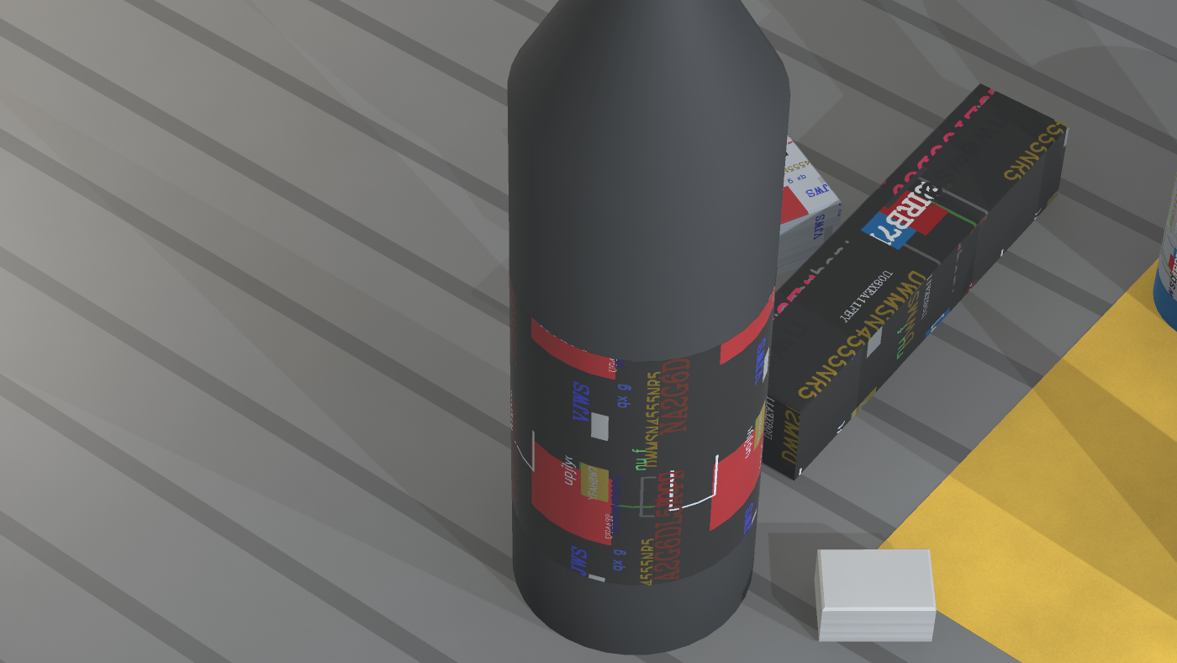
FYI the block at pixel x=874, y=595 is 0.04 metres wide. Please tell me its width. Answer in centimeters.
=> 4 cm
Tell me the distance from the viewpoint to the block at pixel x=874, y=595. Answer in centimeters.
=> 106.2 cm
